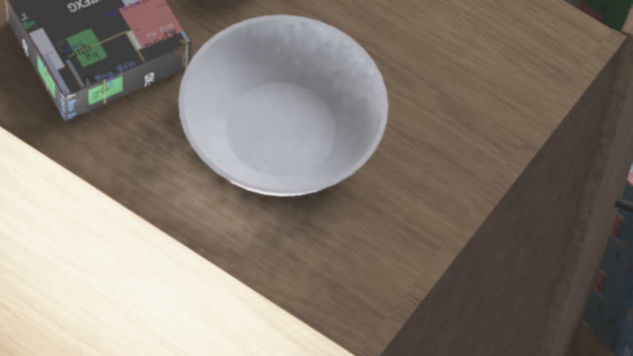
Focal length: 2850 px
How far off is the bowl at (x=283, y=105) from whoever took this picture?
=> about 1.62 metres
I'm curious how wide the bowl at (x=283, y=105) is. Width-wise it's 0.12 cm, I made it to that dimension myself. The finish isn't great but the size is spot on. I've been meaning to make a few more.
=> Roughly 0.12 metres. The 0.12 cm figure must have the wrong number or unit.
